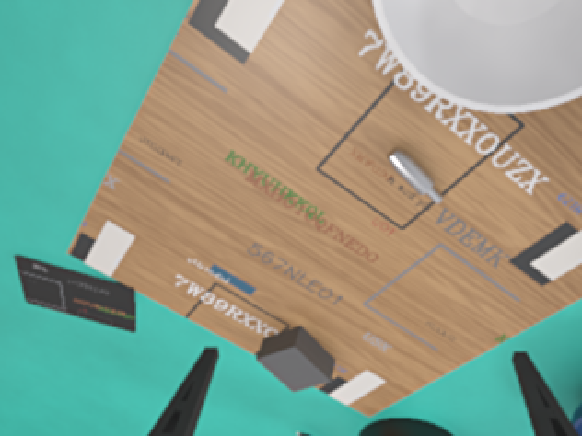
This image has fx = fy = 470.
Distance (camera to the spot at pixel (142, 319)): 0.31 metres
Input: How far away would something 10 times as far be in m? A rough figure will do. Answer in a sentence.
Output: Going by the figure you gave, it's 3.1 metres.
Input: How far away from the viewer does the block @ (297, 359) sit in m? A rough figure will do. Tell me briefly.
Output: Depth: 0.27 metres.
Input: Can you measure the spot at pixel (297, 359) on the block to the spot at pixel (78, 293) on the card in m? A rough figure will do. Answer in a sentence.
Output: I get 0.14 metres.
